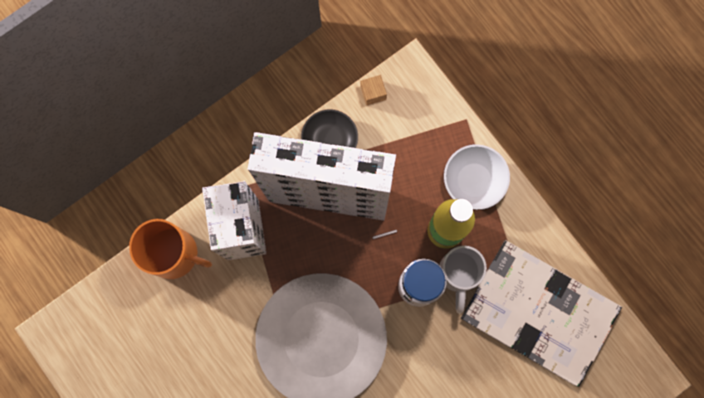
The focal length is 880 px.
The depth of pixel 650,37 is 2.2 metres.
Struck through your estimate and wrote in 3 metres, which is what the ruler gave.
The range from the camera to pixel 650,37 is 3 metres.
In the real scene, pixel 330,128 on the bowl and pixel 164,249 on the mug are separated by 0.5 metres, point to point.
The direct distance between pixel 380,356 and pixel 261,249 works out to 0.3 metres.
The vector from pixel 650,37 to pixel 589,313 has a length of 1.4 metres.
